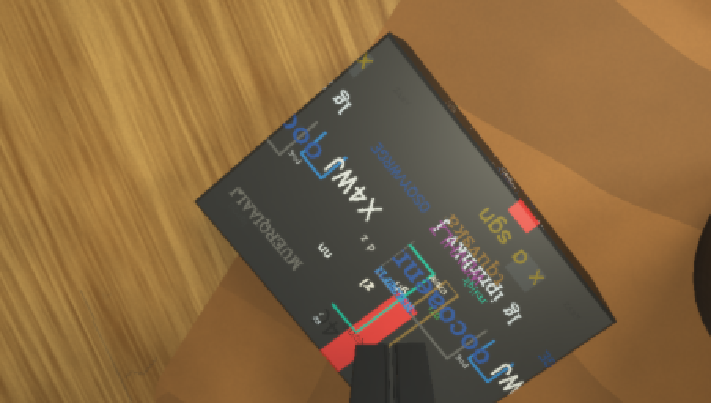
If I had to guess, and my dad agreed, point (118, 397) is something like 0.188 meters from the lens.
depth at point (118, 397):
0.218 meters
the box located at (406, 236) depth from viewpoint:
0.153 meters
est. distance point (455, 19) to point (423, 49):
0.011 meters
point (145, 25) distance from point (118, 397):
0.115 meters
